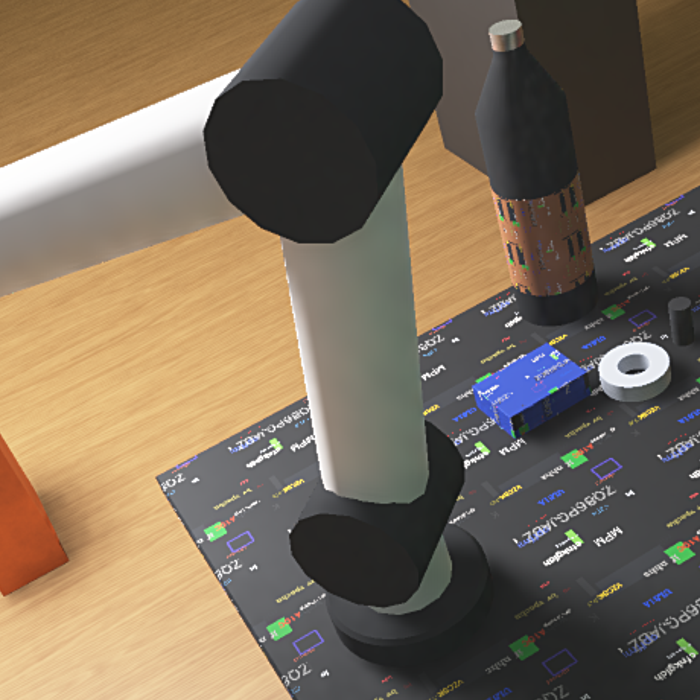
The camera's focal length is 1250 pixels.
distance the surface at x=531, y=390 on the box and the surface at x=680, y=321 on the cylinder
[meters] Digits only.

0.16

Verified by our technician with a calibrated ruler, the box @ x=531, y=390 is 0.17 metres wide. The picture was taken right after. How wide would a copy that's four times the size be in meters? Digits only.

0.68

